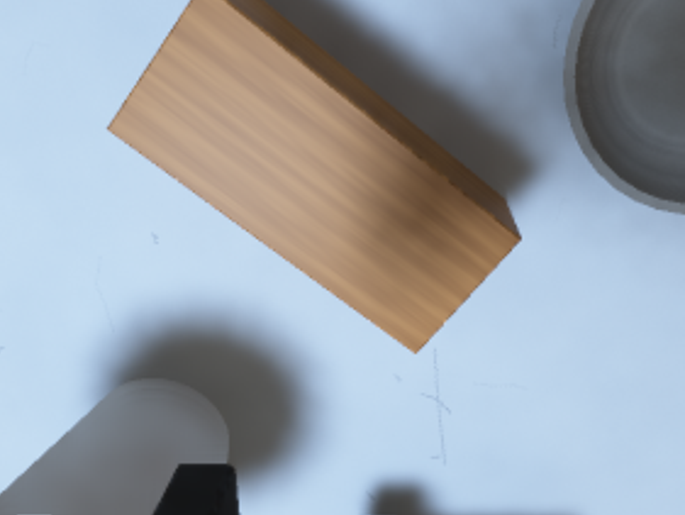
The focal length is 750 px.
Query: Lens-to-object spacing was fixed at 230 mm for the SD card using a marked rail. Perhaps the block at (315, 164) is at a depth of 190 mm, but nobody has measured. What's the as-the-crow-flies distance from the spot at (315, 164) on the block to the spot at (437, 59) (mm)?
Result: 54 mm
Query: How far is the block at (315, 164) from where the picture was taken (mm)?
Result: 186 mm
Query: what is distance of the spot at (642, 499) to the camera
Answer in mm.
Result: 257 mm
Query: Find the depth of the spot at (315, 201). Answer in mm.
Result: 190 mm
